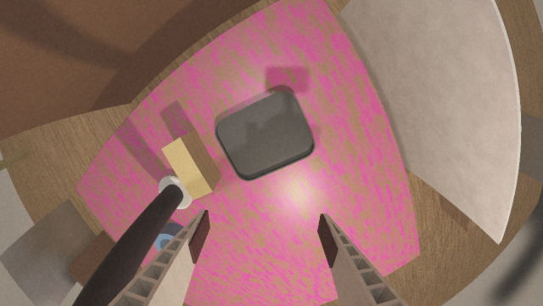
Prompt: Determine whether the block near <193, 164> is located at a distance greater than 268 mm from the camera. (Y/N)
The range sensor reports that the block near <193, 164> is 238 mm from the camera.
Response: N

